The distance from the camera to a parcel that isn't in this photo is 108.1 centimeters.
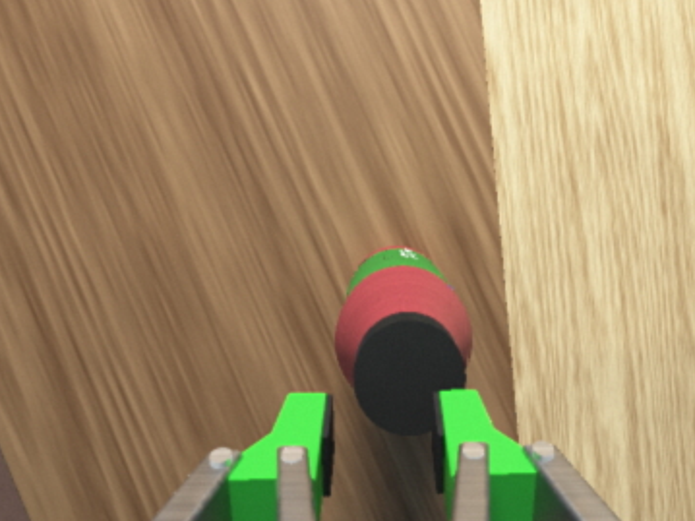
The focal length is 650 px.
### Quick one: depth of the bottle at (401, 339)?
approx. 17.7 centimeters

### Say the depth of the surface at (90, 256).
approx. 32.9 centimeters

